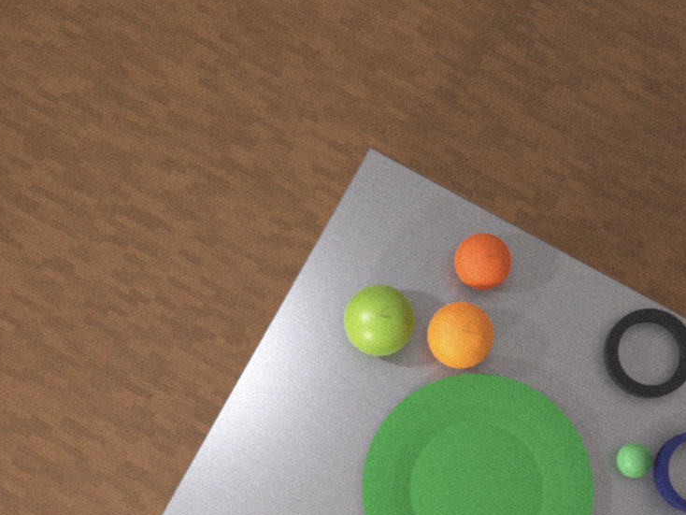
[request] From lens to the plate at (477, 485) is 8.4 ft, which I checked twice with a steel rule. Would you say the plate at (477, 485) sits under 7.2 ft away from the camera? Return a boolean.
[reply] false
